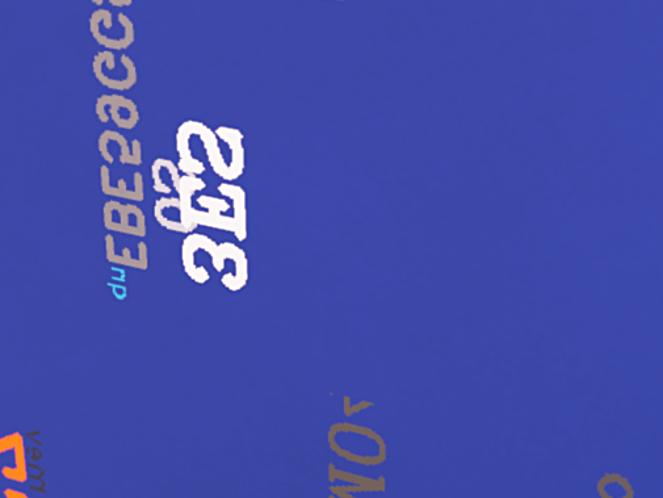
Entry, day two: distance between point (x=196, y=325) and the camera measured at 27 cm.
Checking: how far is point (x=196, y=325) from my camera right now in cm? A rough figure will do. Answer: 27
